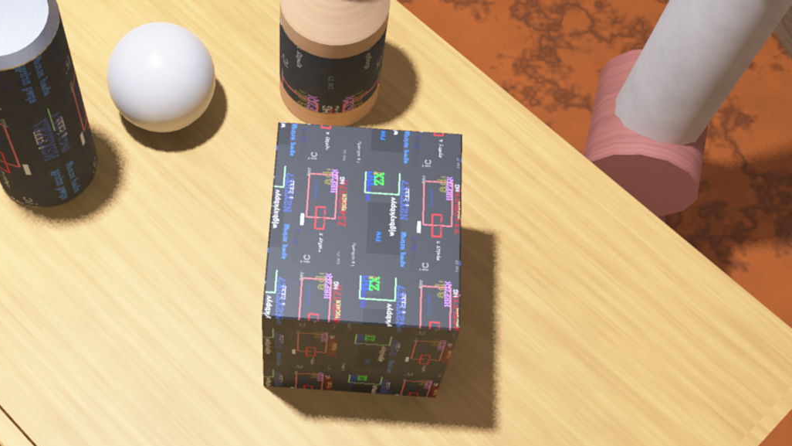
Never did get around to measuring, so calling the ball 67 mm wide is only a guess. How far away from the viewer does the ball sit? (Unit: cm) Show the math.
Physical size ≈ 5.5 cm
Opposite edges: (106, 77), (214, 77)
Size in pixels = 214 - 106 = 108 px
Focal length ≈ 1220 px
Depth = focal length * physical size / size in pixels = 1220 * 5.5 / 108 = 62.1 cm
